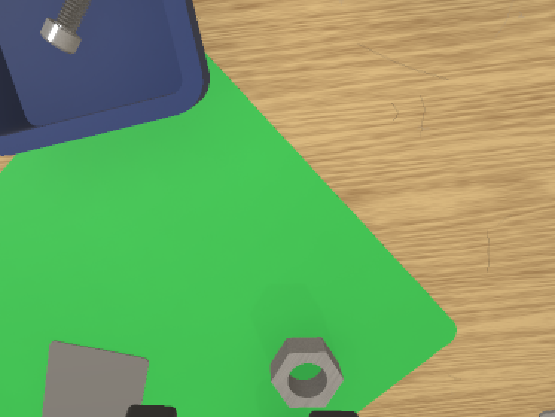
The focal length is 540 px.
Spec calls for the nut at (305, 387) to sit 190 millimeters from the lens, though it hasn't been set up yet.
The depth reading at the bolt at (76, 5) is 225 millimeters.
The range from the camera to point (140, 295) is 272 millimeters.
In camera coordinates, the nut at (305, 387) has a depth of 281 millimeters.
